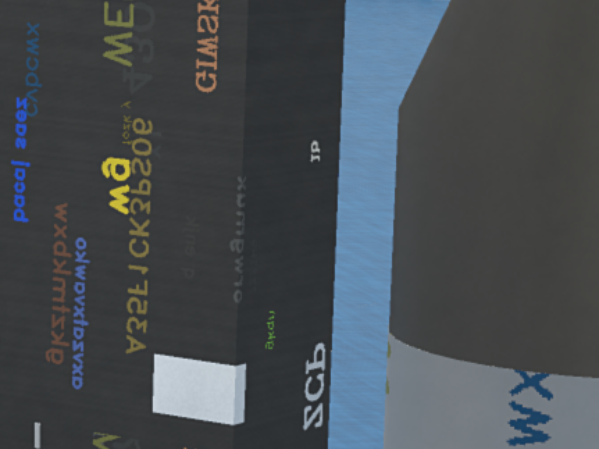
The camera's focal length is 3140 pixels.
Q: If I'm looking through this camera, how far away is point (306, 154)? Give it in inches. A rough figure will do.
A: 34 in.
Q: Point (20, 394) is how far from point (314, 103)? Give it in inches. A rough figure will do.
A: 5 in.
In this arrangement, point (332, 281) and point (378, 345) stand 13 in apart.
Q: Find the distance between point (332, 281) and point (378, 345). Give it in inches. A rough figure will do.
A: 13 in.
